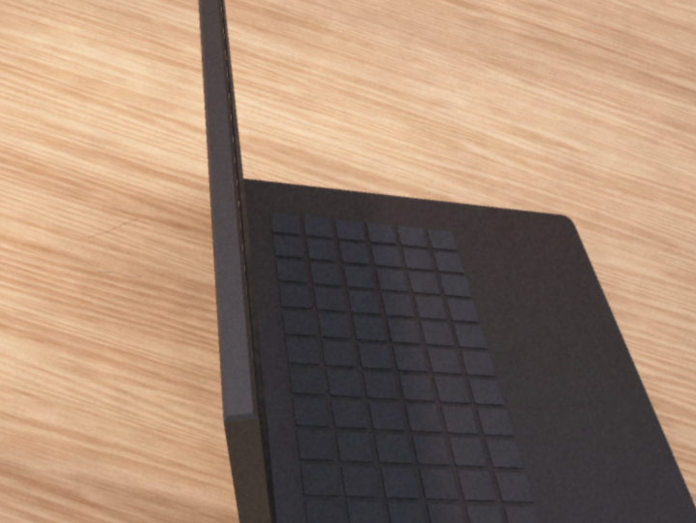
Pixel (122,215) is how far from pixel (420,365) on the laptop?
About 18.5cm.

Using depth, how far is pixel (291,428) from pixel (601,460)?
About 15.8cm.

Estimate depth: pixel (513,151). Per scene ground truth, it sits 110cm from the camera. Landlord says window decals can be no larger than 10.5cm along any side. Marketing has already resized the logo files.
110cm.

